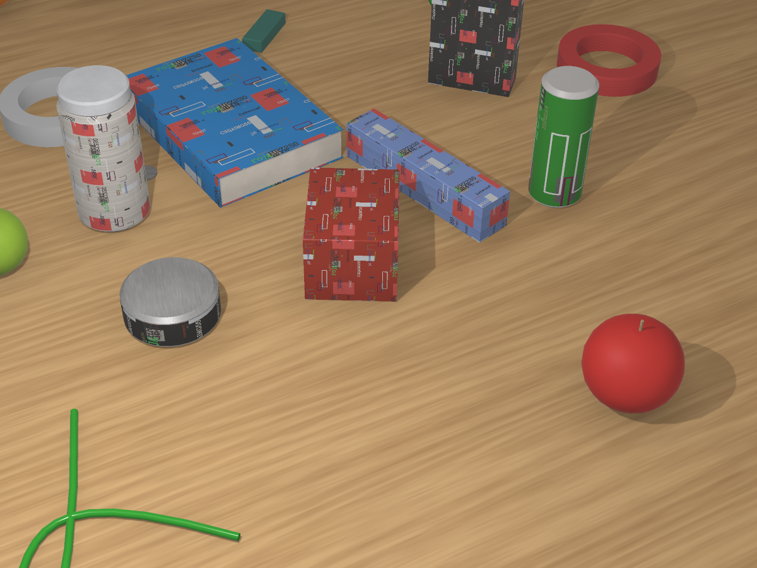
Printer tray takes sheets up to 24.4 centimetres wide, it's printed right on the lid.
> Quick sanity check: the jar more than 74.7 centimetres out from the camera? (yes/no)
yes
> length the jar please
15.6 centimetres
